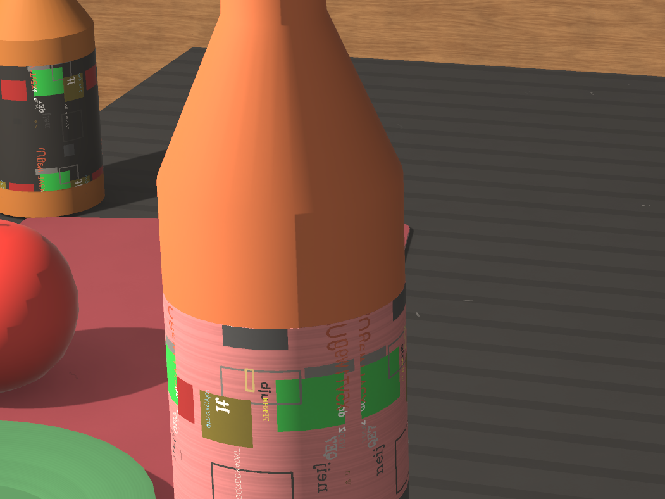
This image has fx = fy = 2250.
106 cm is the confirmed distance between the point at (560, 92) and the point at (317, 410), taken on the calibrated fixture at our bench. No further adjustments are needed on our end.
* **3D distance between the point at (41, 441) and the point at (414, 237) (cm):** 44
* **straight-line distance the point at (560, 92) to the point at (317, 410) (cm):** 106
